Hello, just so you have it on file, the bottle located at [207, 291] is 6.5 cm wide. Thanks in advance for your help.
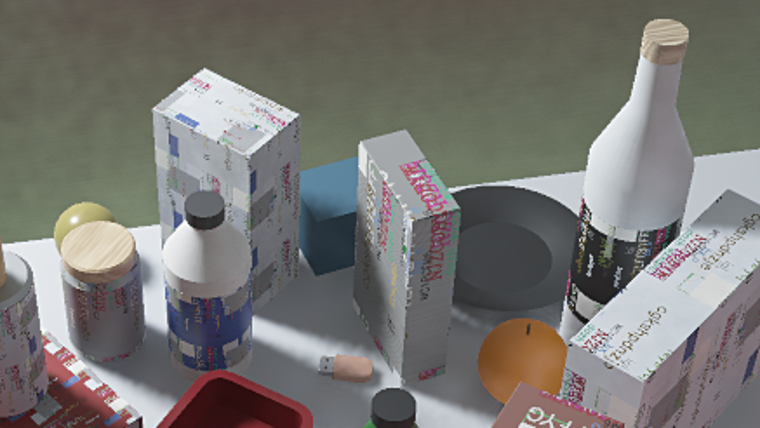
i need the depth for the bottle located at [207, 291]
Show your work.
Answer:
Actual span = 6.5 cm (from the question)
Edges: (166, 287), (251, 281)
Span in the image = √((251 − 166)² + (287 − 281)²) = 85 px
Focal length ≈ 1750 px
Distance = focal length × actual span / span in the image = 1750 × 6.5 / 85 = 133.8 cm
